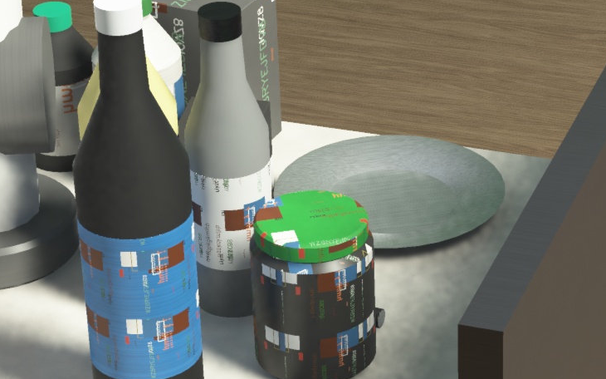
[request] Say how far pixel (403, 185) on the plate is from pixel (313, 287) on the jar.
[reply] 0.3 m
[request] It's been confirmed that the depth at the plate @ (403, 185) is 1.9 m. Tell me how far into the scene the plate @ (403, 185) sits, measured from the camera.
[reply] 1.9 m
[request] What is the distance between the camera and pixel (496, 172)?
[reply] 1.89 m
